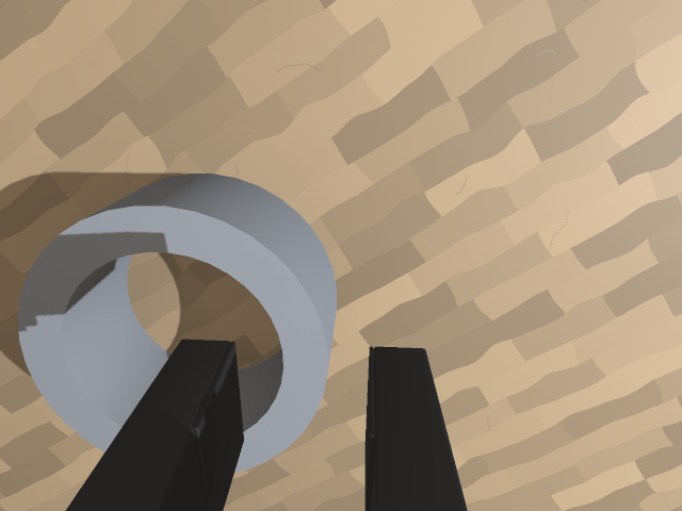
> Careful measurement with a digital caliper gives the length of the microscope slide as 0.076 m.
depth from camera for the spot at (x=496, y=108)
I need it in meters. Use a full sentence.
Along the camera's viewing axis, the spot at (x=496, y=108) is 0.179 m out.
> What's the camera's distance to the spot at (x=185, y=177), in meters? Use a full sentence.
In camera coordinates, the spot at (x=185, y=177) has a depth of 0.188 m.
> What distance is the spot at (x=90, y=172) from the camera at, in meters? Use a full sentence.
The camera sees the spot at (x=90, y=172) at a depth of 0.196 m.
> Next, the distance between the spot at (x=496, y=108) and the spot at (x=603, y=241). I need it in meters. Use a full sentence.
Taking depth into account, the spot at (x=496, y=108) and the spot at (x=603, y=241) are 0.069 m apart.
